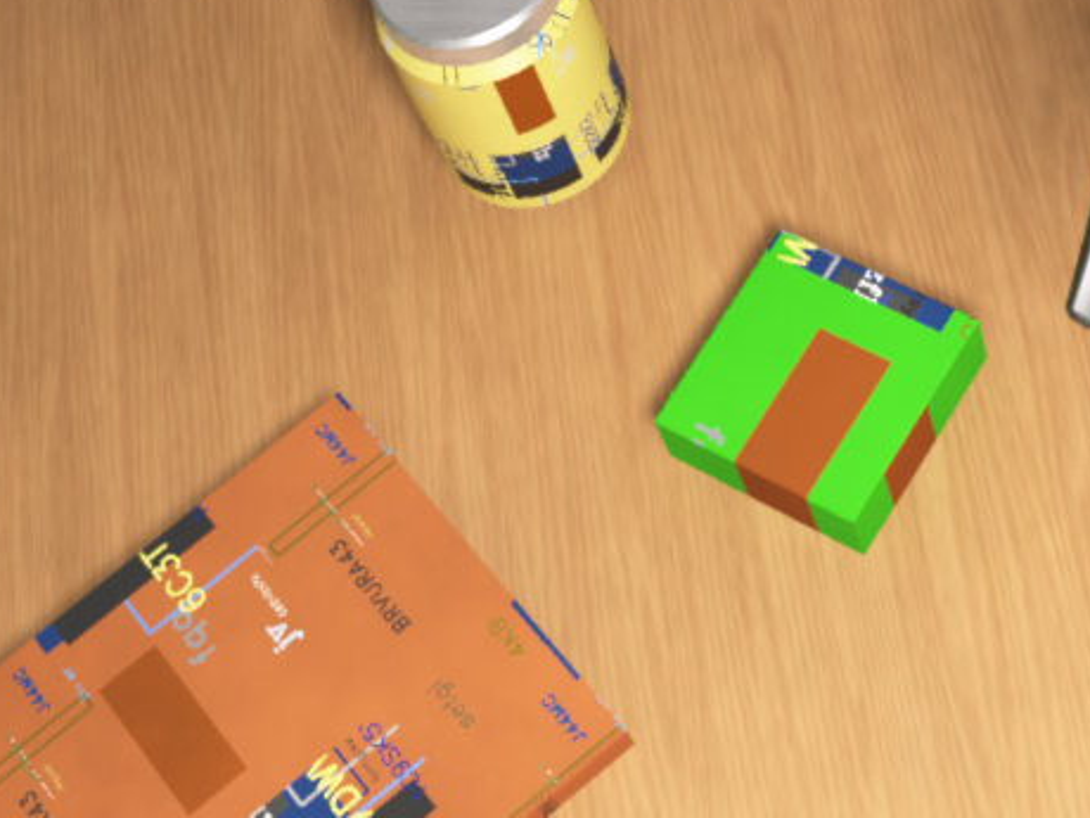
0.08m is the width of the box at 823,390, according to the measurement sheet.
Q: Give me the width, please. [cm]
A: 8
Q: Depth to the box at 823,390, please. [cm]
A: 90.6
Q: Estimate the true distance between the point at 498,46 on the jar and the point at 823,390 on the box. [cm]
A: 15.2
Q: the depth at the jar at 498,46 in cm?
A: 91.1
